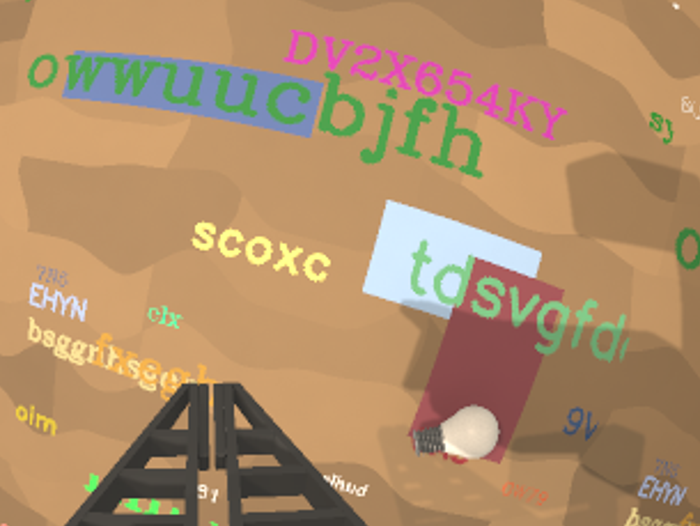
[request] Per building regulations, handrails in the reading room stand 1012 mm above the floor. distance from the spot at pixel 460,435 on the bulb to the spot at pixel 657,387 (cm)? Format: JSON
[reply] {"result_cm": 11.1}
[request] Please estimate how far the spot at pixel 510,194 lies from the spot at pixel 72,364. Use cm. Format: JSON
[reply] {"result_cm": 21.9}
